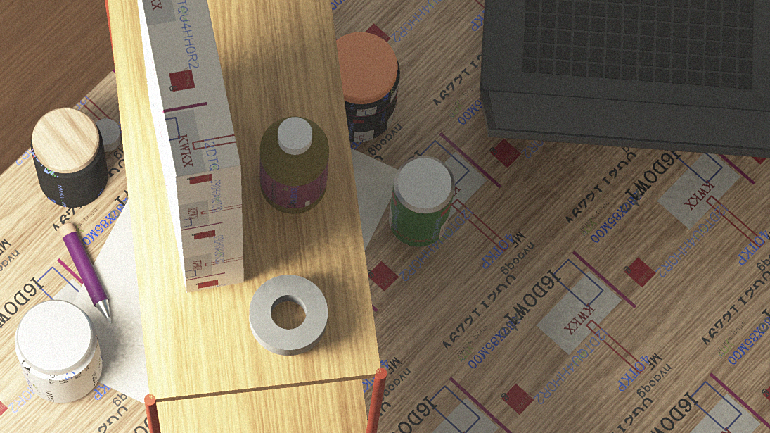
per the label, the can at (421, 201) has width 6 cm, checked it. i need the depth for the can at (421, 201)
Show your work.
Real span ≈ 6.0 cm (as stated)
Opposite edges: (392, 195), (450, 207)
Apparent span = √((450 - 392)² + (207 - 195)²) = 59 px
Focal length ≈ 2490 px
Distance = focal length × real span / apparent span = 2490 × 6.0 / 59 = 253.2 cm
